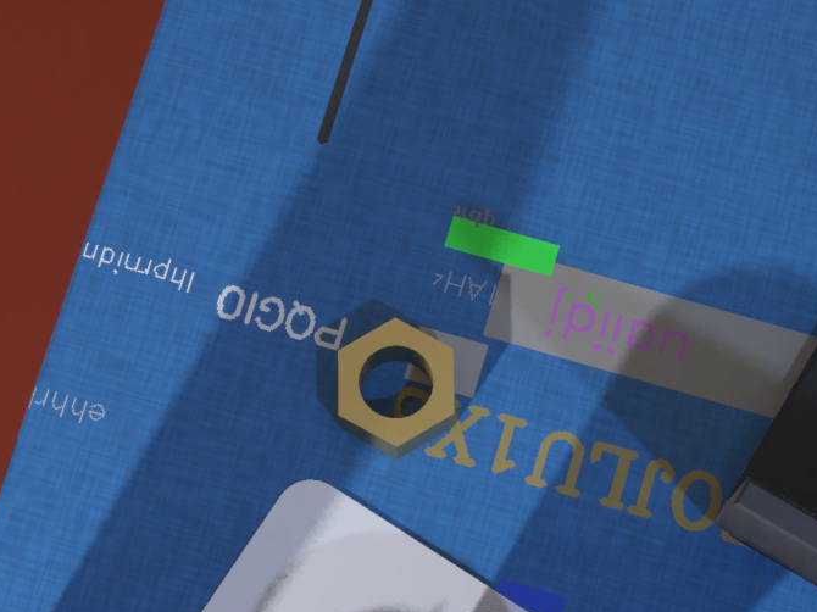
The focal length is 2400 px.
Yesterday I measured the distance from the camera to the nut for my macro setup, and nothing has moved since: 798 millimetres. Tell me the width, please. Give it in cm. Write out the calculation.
Depth = 79.8 cm (your figure)
Opposite edges: (338, 390), (452, 387)
Size in the image = √((452 - 338)² + (390 - 387)²) = 114 px
True size = depth · size in the image / focal length = 79.8 · 114 / 2400 = 3.8 cm
